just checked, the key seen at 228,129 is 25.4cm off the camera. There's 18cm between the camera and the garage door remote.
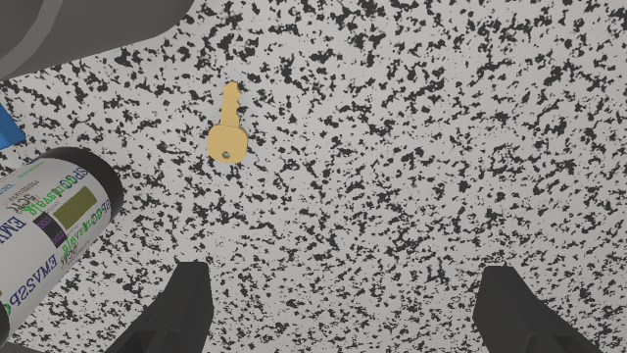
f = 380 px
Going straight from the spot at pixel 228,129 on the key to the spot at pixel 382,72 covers 10.7cm.
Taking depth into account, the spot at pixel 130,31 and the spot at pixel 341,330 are 28.7cm apart.
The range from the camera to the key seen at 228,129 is 25.4cm.
